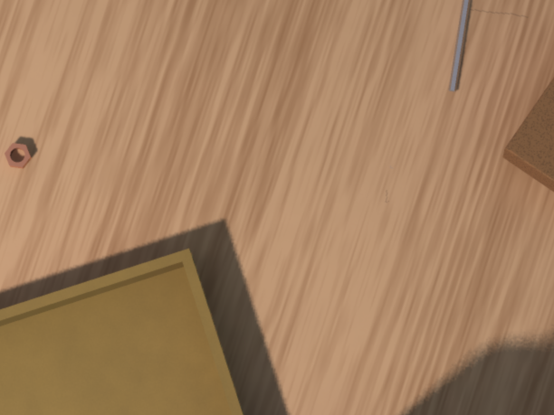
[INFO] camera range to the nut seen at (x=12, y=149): 2.14 m.
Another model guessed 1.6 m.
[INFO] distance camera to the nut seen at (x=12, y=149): 2.14 m.
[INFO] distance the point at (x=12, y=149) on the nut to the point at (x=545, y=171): 0.3 m.
